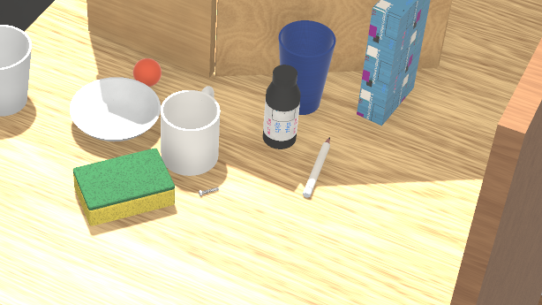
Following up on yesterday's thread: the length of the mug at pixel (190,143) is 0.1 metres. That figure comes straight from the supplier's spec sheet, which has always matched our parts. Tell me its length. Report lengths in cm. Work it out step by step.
True size ≈ 10.0 cm (your figure)
No estimate is needed, so the answer is 10.0 cm.
